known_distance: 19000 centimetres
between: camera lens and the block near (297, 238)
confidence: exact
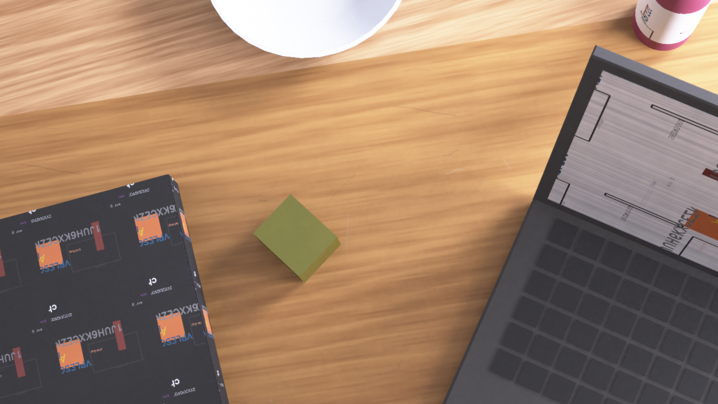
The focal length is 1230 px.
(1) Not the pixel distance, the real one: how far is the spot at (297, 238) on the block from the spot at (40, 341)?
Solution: Straight line: 18.2 centimetres.
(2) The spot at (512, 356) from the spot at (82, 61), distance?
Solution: It's about 36.7 centimetres.
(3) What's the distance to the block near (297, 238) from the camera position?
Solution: It looks closer to 81.3 centimetres, so I'd double-check that 19000 centimetres.
